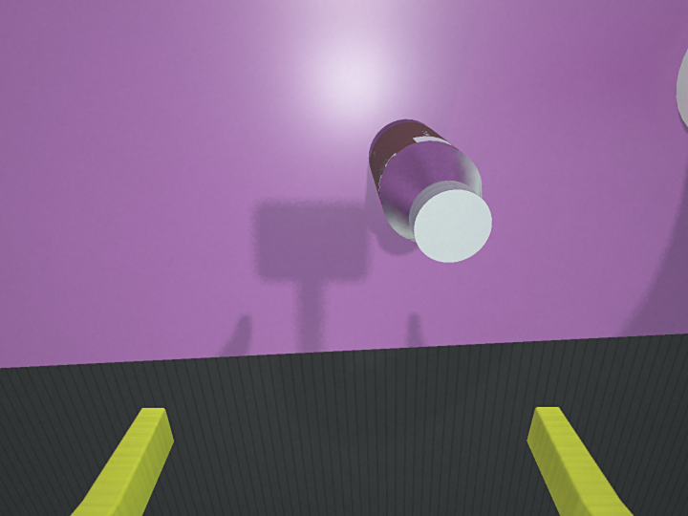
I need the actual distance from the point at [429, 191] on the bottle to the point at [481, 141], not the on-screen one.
5.4 inches

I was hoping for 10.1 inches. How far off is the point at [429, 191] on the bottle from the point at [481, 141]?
5.4 inches

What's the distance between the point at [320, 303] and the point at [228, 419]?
53 inches

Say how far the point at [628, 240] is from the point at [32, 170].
16.3 inches

